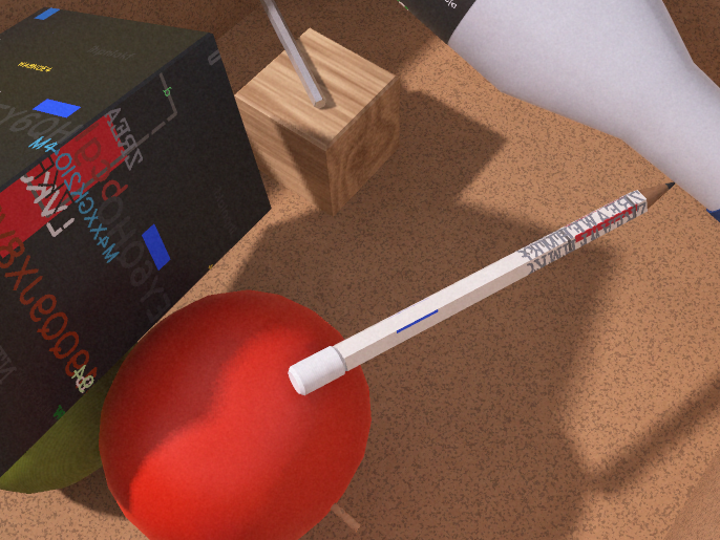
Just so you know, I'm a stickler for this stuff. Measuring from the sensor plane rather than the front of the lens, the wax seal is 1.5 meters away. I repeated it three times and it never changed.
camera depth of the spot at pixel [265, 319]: 0.245 meters
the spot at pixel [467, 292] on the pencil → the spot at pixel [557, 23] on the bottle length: 0.081 meters
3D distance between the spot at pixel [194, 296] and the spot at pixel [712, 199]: 0.198 meters
